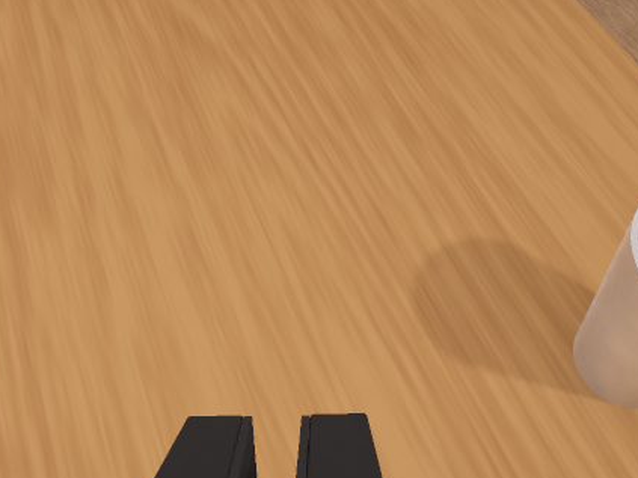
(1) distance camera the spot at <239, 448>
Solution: about 0.084 metres
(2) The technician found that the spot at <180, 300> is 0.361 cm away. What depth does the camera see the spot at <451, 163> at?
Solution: about 0.411 metres
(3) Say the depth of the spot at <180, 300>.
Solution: That 0.361 cm doesn't fit this picture. I'd estimate 0.361 metres.
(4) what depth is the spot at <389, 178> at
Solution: about 0.406 metres
